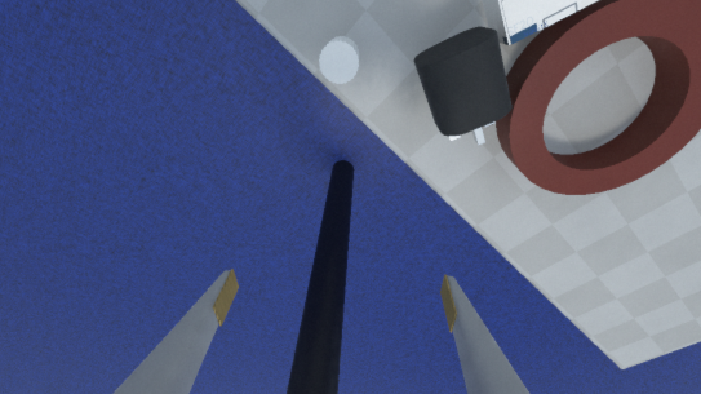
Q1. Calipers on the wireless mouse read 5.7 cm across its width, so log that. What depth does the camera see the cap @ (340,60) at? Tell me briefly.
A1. Its depth is about 16.5 cm.

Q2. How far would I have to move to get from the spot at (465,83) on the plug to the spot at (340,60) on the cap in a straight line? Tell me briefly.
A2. About 6.6 cm, straight-line.

